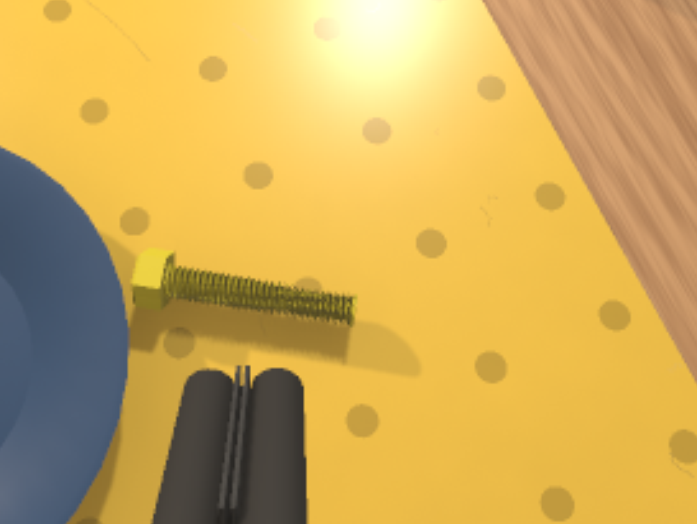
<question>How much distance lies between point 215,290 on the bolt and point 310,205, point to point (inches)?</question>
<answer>Approx. 2 inches.</answer>
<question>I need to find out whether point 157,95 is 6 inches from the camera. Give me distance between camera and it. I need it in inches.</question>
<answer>Approx. 10.4 inches.</answer>
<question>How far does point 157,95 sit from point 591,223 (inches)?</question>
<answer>Approx. 6.7 inches.</answer>
